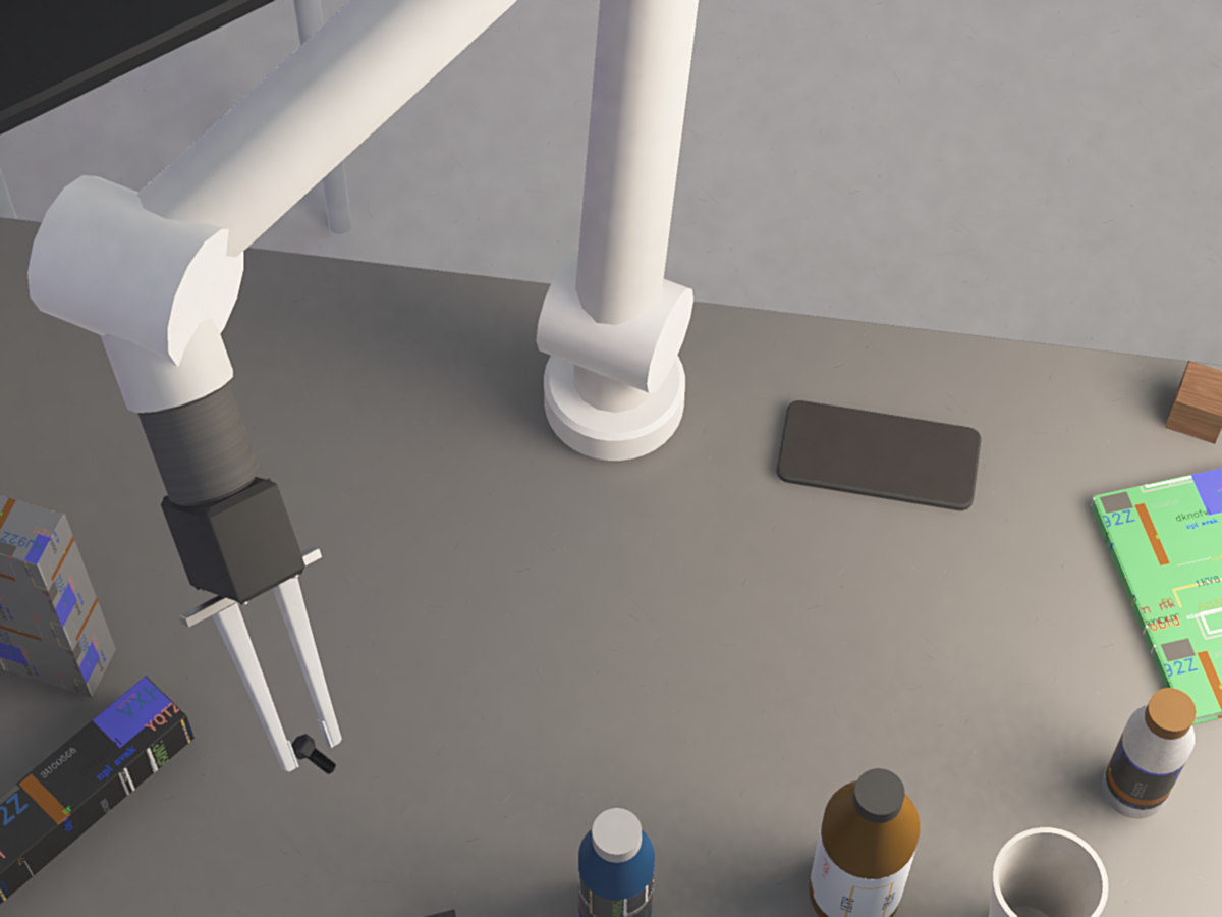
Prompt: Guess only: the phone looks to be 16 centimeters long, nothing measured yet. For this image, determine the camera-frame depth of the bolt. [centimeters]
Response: Roughly 136 centimeters.

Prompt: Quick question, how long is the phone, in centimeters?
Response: Roughly 14 centimeters.

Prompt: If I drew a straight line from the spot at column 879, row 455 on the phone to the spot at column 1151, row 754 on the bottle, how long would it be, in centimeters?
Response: Roughly 32 centimeters.

